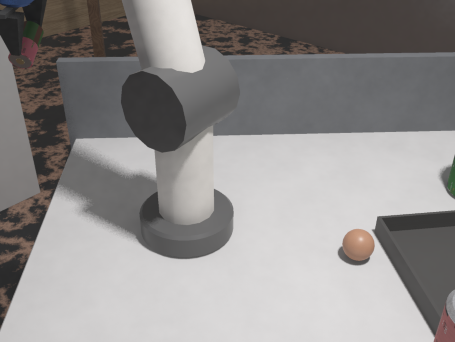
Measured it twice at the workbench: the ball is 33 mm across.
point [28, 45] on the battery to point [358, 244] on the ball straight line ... 440 mm
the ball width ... 33 mm
